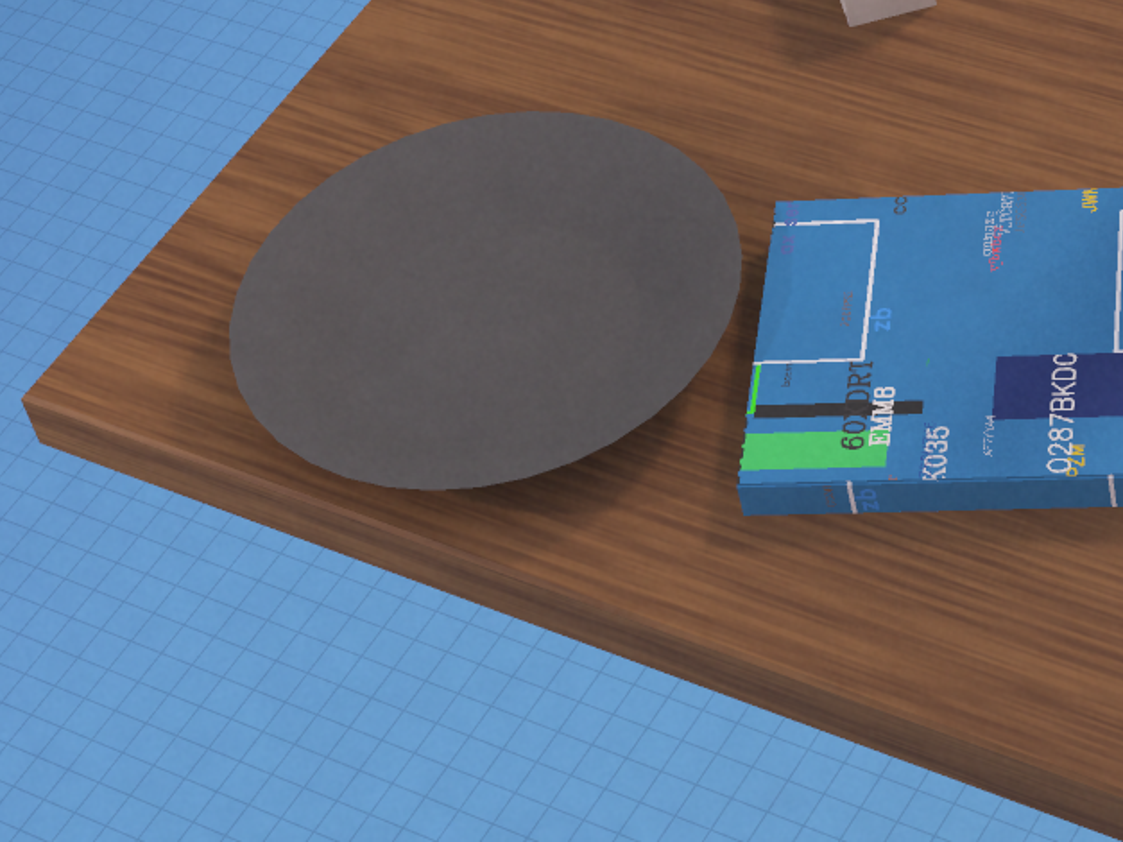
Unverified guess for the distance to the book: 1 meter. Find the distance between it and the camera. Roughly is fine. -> roughly 1.3 meters
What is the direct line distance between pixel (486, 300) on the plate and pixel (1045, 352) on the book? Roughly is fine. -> roughly 0.2 meters
